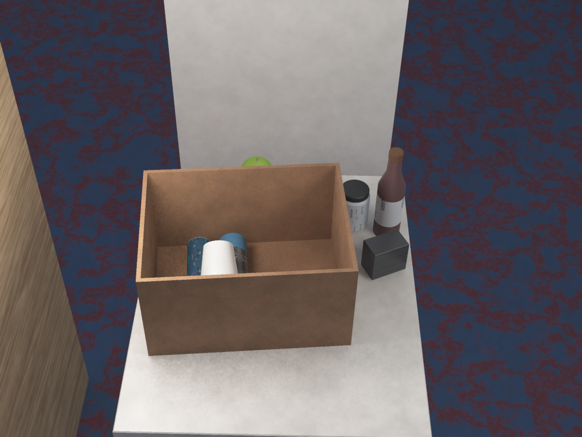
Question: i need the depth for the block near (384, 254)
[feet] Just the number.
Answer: 5.8

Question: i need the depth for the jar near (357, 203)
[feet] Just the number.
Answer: 6.1

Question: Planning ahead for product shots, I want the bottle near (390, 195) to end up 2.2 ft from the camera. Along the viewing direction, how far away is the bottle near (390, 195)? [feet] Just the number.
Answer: 5.9

